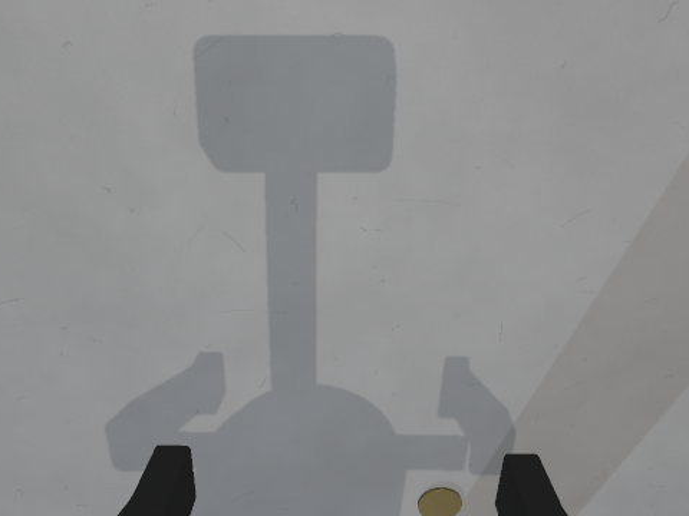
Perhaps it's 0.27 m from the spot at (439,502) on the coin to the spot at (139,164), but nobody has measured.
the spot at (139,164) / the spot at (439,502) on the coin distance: 0.22 m
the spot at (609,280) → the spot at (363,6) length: 0.15 m
